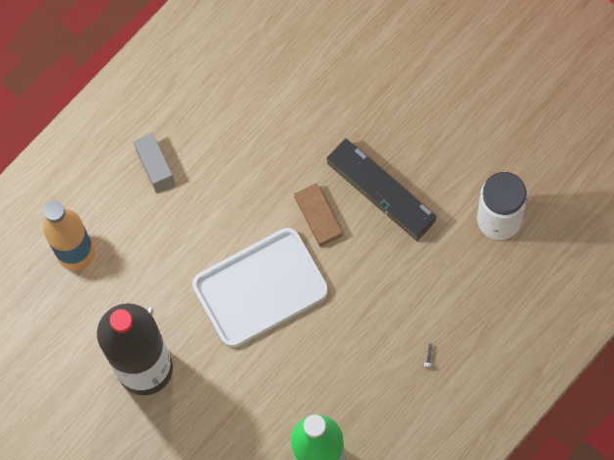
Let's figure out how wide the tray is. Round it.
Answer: 0.2 metres
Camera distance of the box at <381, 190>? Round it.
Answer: 3.3 metres
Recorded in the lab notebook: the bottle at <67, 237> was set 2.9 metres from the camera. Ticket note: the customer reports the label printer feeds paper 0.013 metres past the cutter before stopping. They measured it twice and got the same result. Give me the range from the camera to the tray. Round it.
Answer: 3 metres
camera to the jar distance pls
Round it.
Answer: 2.9 metres
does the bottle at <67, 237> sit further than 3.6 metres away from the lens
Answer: no
